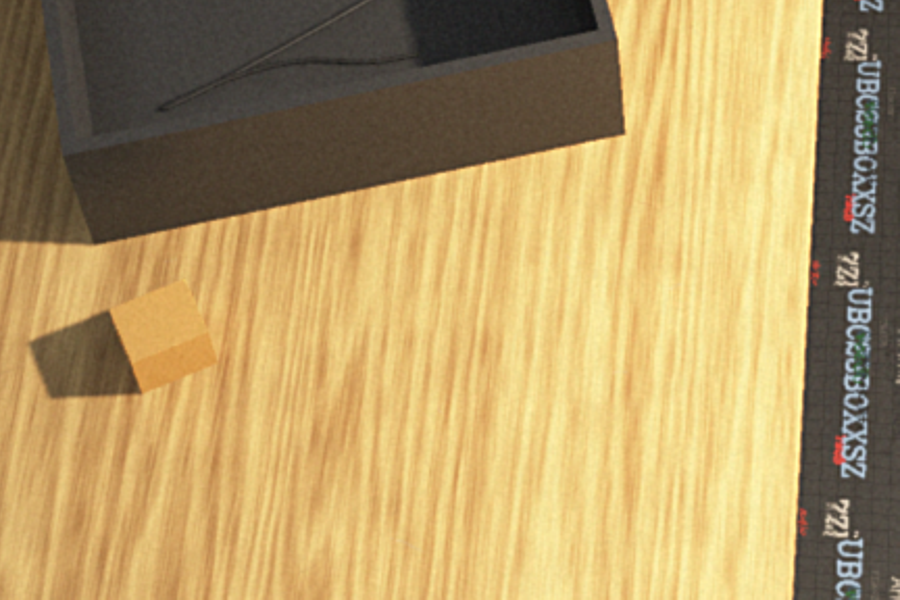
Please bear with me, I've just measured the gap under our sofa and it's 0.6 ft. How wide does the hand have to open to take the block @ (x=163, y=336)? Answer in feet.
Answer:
0.2
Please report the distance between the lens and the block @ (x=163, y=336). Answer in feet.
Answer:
6.9
